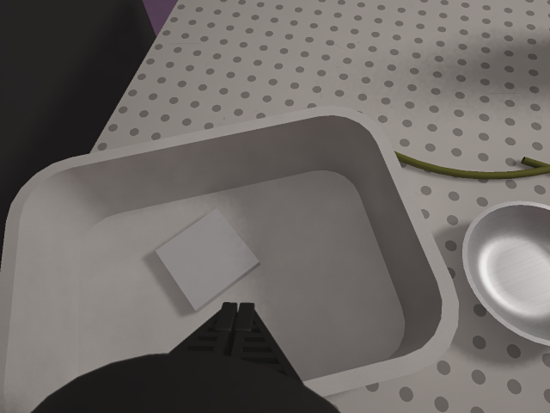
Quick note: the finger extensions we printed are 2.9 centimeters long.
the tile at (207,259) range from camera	25.4 centimeters
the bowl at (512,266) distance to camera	25 centimeters
